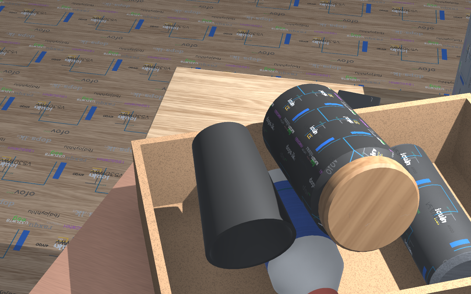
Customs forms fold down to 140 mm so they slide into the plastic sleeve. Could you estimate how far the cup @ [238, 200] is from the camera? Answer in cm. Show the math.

Actual size ≈ 10.8 cm
Edges: (235, 122), (253, 266)
Size in the image = sqrt((253 - 235)^2 + (266 - 122)^2) = 145 px
Focal length ≈ 750 px
Depth = focal length * actual size / size in the image = 750 * 10.8 / 145 = 55.9 cm
